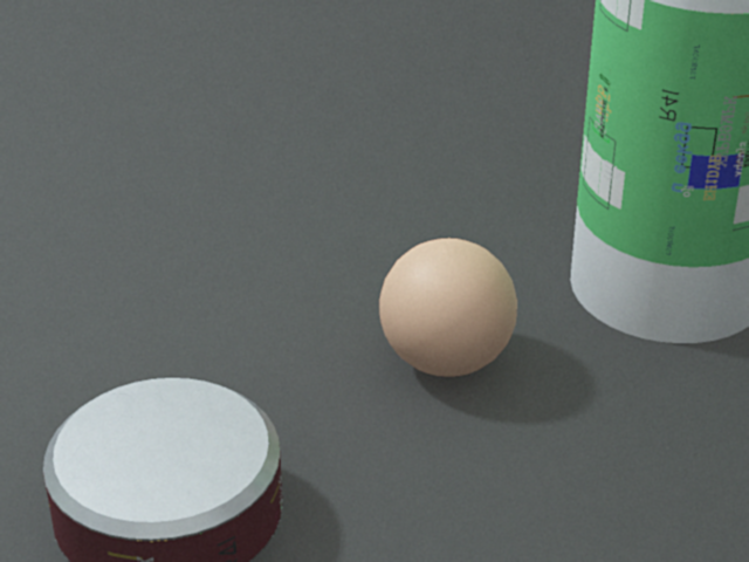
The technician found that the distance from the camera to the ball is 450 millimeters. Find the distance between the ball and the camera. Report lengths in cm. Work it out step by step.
Depth ≈ 45.0 cm (as stated)
There's nothing to calculate: the depth is 45.0 cm.
